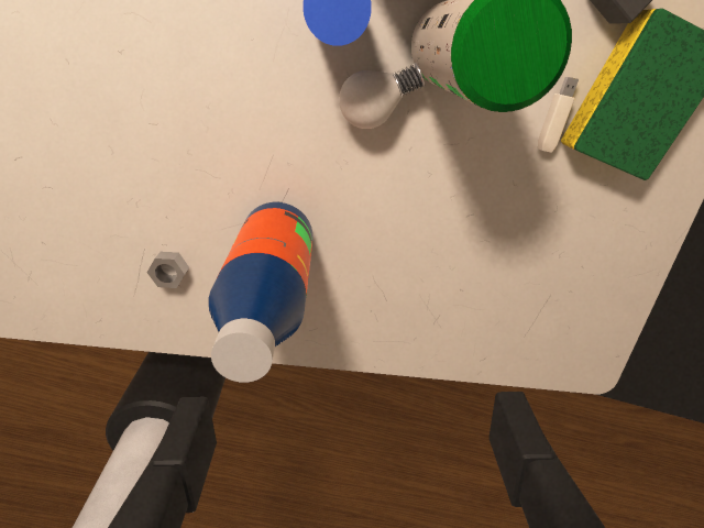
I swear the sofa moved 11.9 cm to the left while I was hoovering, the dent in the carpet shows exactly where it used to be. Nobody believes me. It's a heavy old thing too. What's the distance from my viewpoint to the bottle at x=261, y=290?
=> 26 cm
